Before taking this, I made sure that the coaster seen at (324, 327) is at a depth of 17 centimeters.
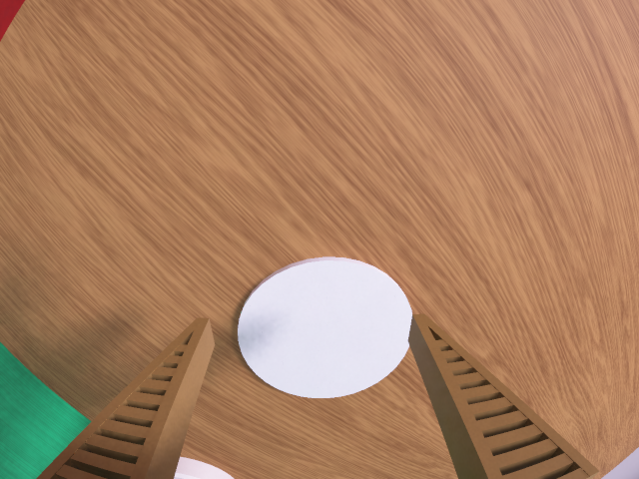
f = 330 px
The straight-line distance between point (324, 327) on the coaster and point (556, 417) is 29 centimeters.
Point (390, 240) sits 16 centimeters from the camera.
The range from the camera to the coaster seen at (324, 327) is 17 centimeters.
